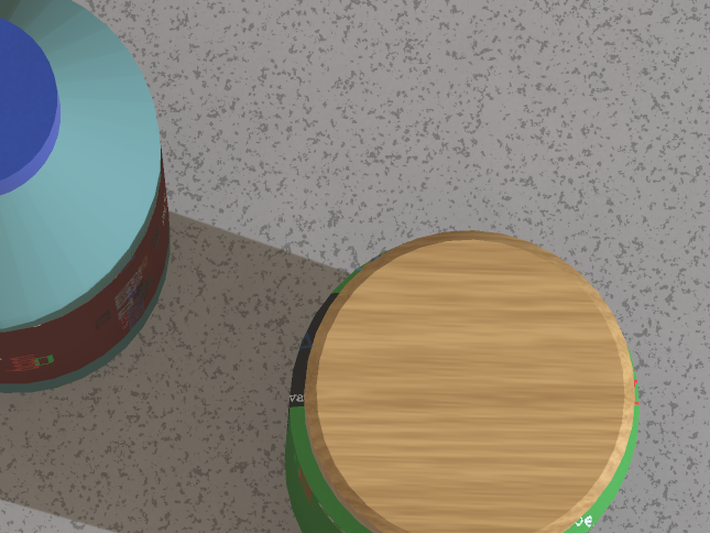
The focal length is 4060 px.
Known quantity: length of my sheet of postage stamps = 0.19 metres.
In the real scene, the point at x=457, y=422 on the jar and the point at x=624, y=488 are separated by 0.124 metres, point to point.
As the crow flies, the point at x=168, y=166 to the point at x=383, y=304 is 0.133 metres.
